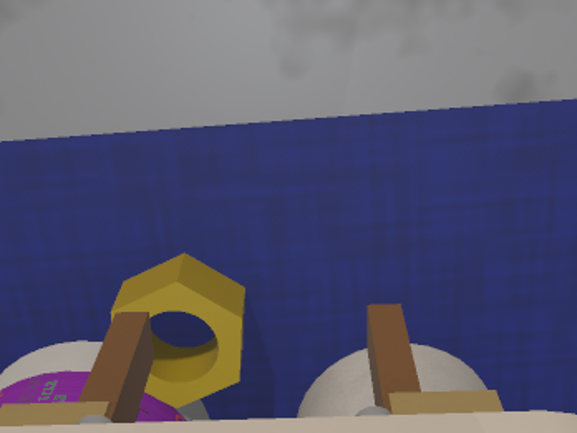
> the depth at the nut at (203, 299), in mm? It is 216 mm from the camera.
216 mm
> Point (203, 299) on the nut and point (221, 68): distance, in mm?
roughly 63 mm
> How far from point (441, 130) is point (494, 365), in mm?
roughly 81 mm
